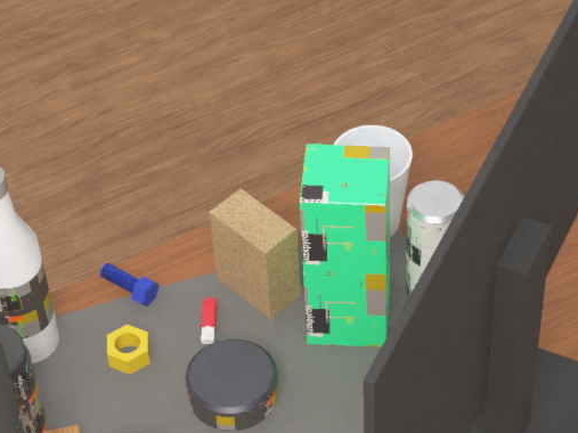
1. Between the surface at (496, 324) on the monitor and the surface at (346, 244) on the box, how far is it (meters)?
0.19
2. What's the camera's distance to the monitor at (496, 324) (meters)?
1.44
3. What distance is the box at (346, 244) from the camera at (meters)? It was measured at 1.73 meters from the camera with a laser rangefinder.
1.73
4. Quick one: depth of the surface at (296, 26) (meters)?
3.41
